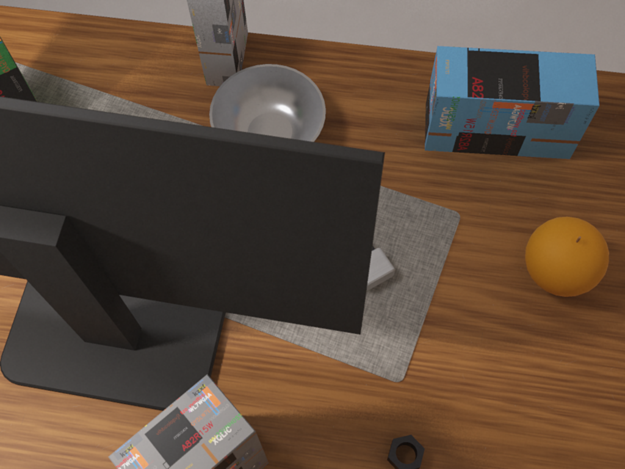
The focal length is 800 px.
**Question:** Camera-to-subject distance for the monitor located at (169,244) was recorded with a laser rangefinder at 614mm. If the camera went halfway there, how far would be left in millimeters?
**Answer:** 307mm

